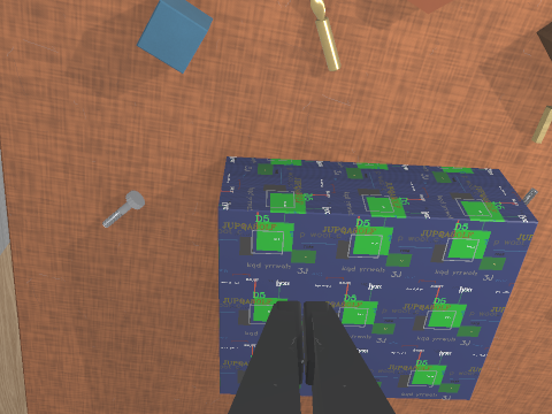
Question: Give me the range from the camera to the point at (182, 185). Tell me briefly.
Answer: Around 400 mm.

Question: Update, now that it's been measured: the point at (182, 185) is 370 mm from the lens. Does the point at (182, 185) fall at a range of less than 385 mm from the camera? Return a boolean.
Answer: True

